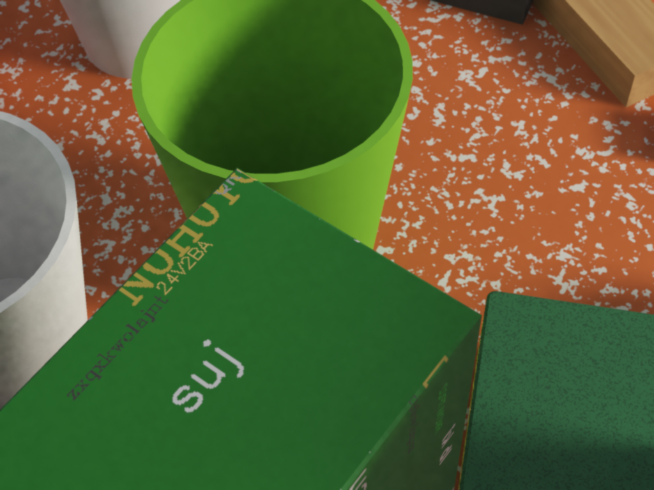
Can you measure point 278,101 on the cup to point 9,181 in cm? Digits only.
9.9

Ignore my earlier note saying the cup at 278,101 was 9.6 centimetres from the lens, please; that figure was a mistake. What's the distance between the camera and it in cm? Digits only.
42.2

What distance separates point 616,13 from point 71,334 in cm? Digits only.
25.8

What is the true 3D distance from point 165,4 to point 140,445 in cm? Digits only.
27

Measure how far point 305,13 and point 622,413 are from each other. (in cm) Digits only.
16.6

